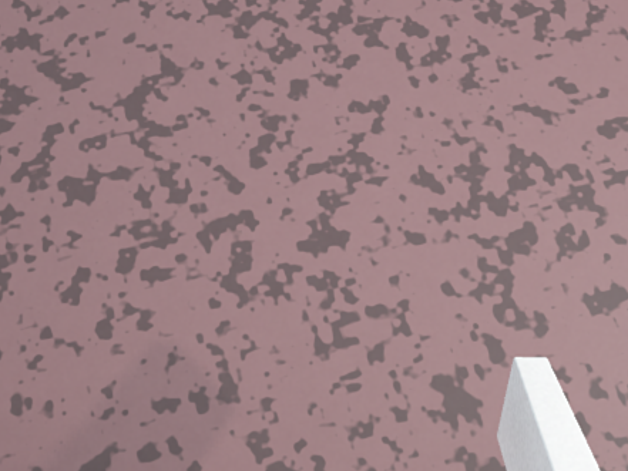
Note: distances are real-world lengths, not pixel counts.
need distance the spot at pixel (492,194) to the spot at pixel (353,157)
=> 1.6 inches
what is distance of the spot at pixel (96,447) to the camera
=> 8.1 inches
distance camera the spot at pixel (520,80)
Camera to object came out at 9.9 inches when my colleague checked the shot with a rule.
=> 9.9 inches
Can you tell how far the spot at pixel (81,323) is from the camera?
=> 8.6 inches
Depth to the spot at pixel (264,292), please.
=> 8.8 inches
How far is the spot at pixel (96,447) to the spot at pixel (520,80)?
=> 6.2 inches
